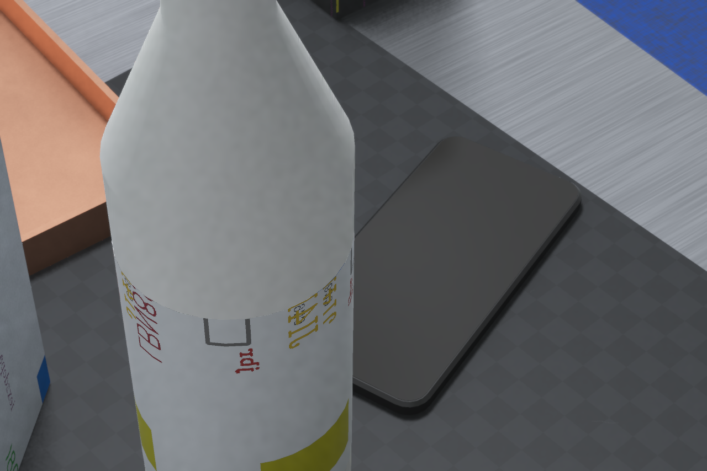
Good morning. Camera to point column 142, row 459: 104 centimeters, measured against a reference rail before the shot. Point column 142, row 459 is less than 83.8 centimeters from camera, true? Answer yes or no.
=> No
